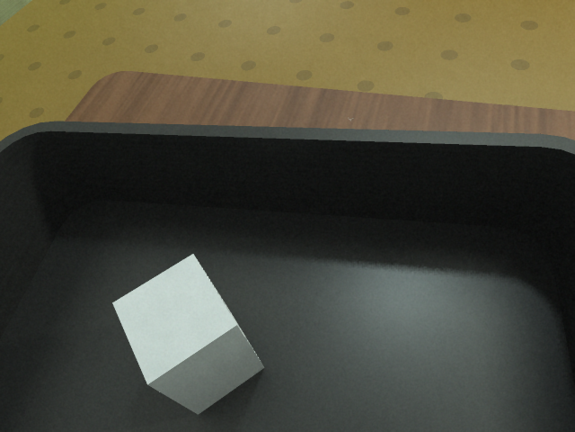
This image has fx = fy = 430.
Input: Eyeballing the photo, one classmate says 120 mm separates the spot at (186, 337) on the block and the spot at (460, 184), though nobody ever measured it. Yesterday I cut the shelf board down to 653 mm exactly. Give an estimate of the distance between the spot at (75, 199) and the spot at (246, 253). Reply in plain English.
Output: The distance is about 88 mm.
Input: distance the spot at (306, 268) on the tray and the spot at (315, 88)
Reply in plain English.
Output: About 111 mm.
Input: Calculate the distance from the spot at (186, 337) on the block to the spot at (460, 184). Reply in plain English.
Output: That's roughly 105 mm.
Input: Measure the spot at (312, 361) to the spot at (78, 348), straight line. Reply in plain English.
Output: The distance is about 89 mm.
